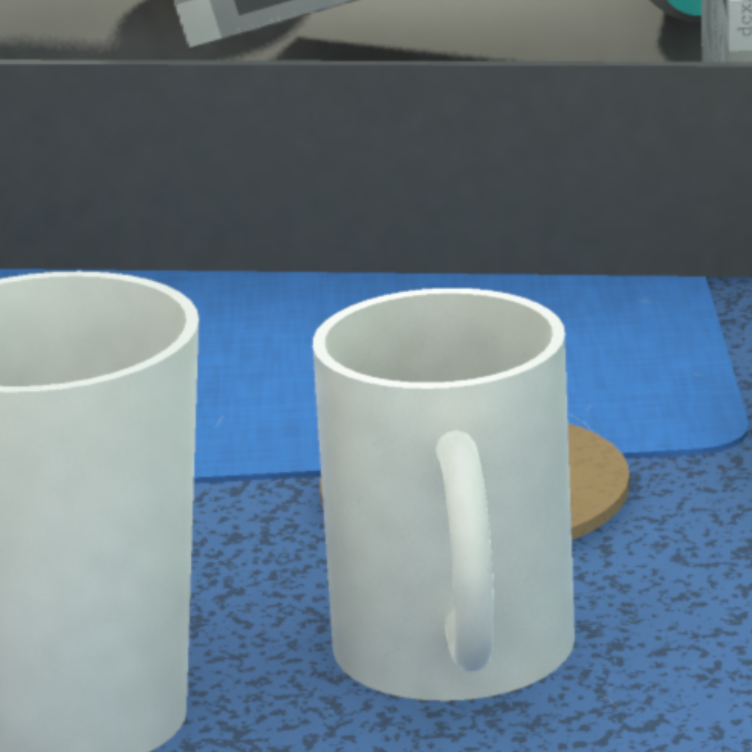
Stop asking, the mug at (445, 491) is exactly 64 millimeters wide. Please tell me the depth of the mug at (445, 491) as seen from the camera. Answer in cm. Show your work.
Actual size: about 6.4 cm (given)
Edges: (323, 498), (569, 490)
Size in pixels = sqrt((569 - 323)^2 + (498 - 490)^2) = 246 px
Focal length: about 3320 px
Distance = focal length * actual size / size in pixels = 3320 * 6.4 / 246 = 86.4 cm
